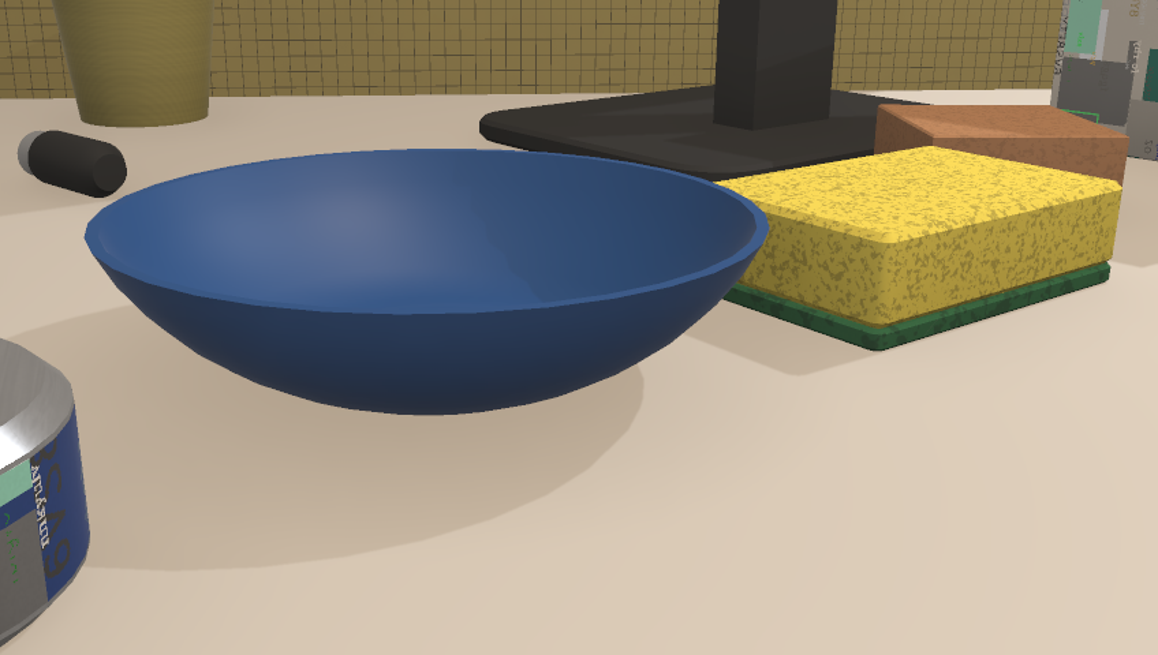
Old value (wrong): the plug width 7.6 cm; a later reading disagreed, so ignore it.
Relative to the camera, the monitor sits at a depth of 59.7 cm.
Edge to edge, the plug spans 2.1 cm.
